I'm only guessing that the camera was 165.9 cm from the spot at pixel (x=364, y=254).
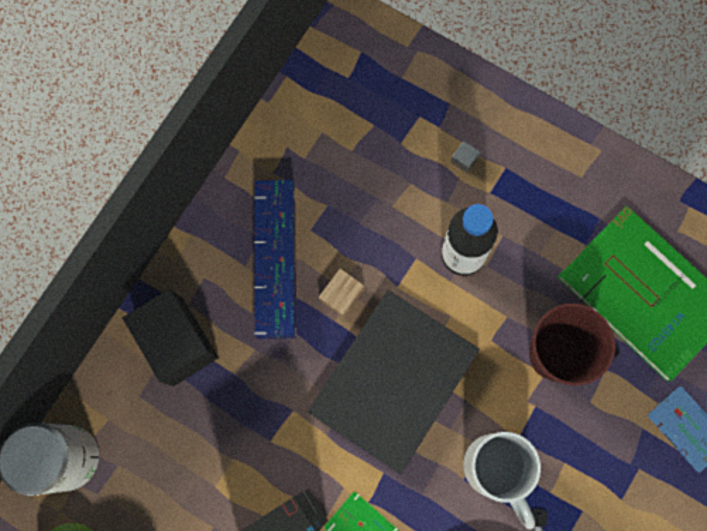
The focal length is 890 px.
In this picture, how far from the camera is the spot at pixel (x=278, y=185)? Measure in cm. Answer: The depth is 106.4 cm.
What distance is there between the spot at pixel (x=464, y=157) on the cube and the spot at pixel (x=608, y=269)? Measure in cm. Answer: Around 21.7 cm, point to point.
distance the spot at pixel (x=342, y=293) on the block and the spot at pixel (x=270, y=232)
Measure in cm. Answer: That's roughly 11.2 cm.
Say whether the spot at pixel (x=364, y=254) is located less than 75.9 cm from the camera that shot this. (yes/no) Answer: no
